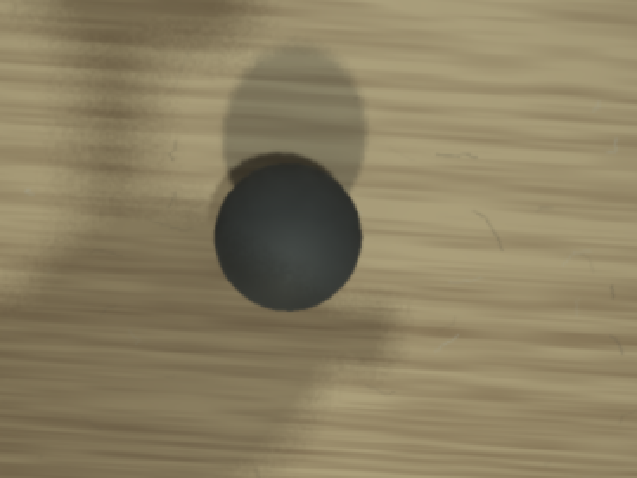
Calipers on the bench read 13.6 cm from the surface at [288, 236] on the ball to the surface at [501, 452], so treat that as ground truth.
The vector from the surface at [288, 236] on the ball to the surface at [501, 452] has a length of 13.6 cm.
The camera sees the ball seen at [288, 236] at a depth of 17.4 cm.
